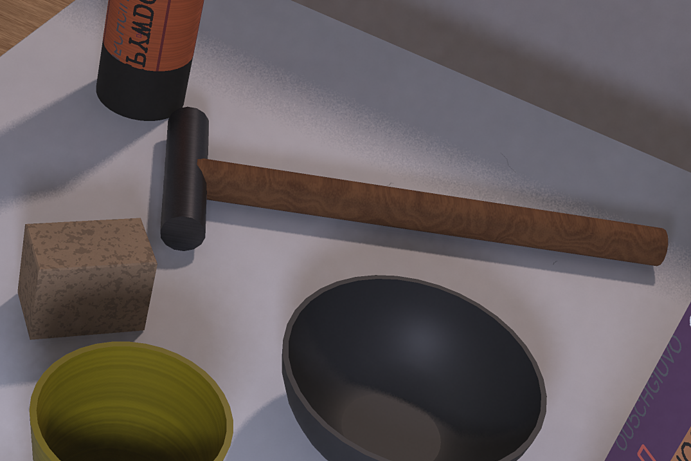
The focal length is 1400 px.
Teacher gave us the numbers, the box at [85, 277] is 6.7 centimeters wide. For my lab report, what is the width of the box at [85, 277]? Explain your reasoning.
Real size ≈ 6.7 cm (from the question)
So the width is 6.7 cm.
